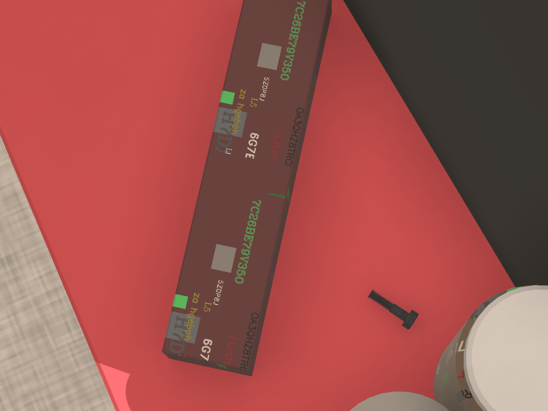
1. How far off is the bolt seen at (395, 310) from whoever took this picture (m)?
0.723
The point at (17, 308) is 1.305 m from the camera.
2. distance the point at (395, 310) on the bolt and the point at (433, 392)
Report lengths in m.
0.042
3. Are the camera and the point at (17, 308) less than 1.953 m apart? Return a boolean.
true
